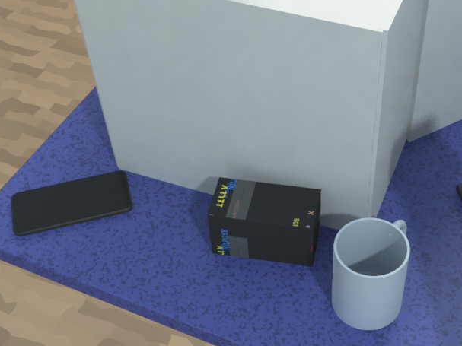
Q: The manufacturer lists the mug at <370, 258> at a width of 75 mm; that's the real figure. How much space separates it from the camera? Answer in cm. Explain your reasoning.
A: Physical span ≈ 7.5 cm (your figure)
Edge pixels: (332, 272), (404, 275)
Span in pixels = √((404 − 332)² + (275 − 272)²) = 72 px
Focal length ≈ 770 px
Distance = focal length × physical span ÷ span in pixels = 770 × 7.5 ÷ 72 = 80.2 cm
